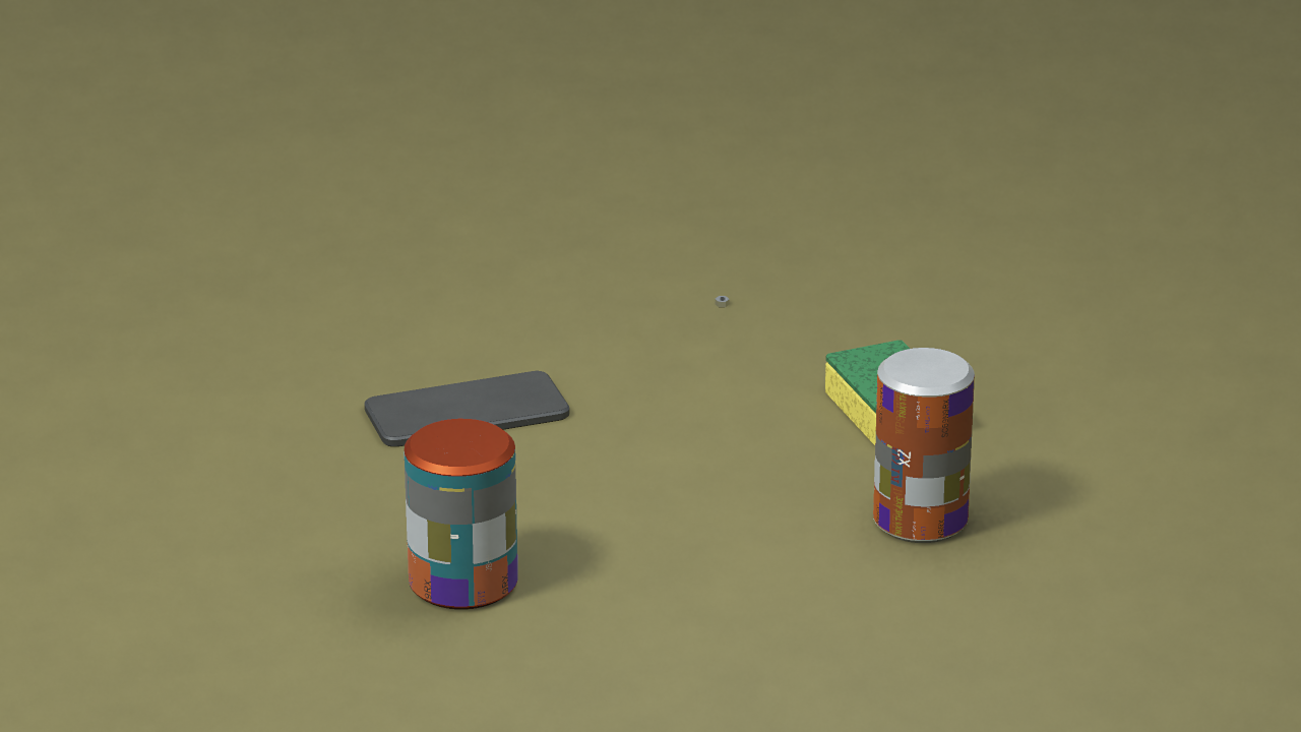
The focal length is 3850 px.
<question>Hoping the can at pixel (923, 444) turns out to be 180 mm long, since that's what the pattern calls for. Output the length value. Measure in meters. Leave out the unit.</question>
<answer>0.13</answer>
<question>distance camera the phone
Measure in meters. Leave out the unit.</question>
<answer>2.82</answer>
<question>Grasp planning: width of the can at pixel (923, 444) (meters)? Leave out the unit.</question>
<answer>0.07</answer>
